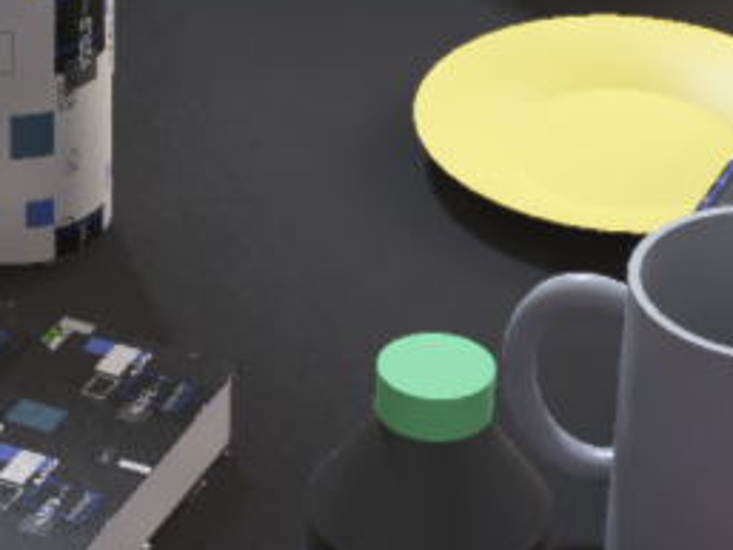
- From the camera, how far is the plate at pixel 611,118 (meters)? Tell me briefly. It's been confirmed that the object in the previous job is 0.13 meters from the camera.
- Roughly 1.49 meters.
